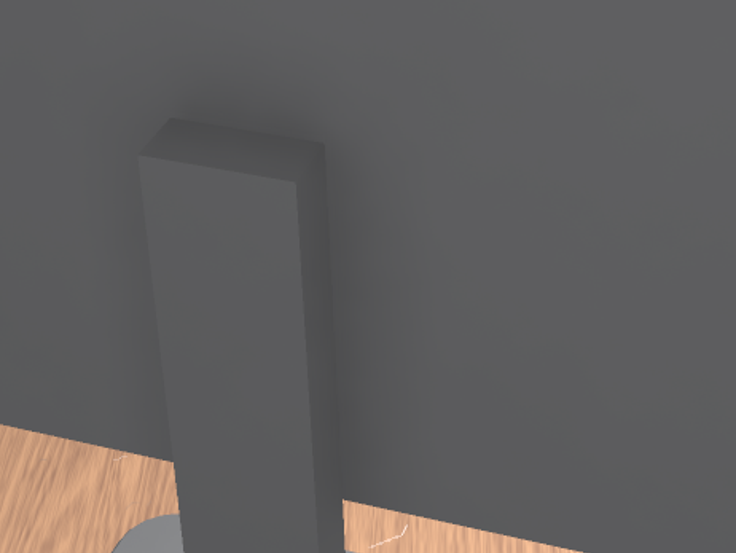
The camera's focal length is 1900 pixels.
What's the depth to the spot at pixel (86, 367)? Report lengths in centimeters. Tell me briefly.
The spot at pixel (86, 367) sits about 71.7cm away.
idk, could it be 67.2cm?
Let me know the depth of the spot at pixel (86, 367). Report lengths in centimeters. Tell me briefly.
Somewhere near 71.7cm.
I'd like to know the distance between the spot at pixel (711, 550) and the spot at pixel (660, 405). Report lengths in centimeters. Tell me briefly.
It comes to 6.3cm.
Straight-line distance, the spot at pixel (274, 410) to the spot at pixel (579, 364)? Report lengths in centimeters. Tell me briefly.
The distance is about 10.7cm.
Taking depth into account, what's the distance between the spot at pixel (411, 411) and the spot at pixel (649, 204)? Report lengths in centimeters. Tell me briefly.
I'd say 13.1cm.
